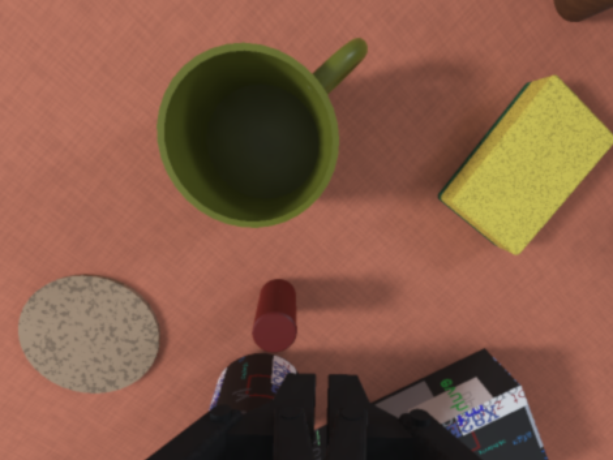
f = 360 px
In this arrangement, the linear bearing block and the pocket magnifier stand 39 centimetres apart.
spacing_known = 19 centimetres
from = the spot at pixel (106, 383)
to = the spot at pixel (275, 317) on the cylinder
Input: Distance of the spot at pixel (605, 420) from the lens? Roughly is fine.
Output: 37 centimetres
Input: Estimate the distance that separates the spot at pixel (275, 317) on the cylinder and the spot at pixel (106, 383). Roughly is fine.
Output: 19 centimetres
